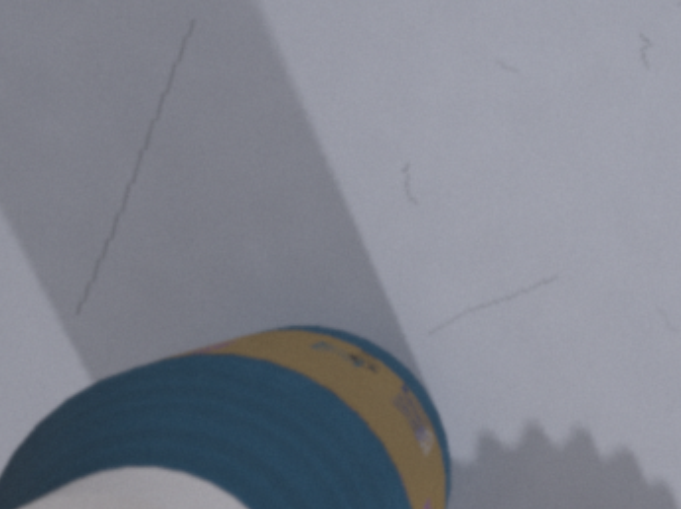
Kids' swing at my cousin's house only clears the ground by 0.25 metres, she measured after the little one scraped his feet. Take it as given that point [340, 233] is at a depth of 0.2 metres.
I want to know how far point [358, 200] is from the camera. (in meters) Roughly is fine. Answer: 0.2 metres
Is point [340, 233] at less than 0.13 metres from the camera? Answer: no
